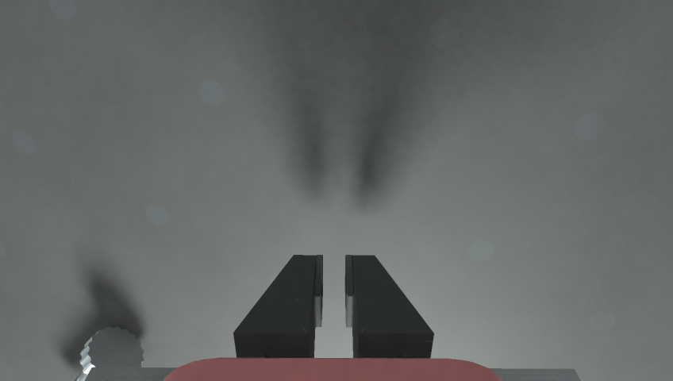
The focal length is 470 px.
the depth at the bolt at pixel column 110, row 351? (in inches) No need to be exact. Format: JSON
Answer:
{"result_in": 8}
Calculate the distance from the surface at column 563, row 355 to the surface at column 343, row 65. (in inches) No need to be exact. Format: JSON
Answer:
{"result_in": 6}
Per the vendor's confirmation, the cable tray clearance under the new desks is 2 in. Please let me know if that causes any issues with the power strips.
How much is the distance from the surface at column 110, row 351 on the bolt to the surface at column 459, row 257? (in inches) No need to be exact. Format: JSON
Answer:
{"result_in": 6}
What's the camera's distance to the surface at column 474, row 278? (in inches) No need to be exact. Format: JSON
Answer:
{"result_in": 7}
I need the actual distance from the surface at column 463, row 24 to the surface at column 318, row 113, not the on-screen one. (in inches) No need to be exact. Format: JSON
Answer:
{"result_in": 2}
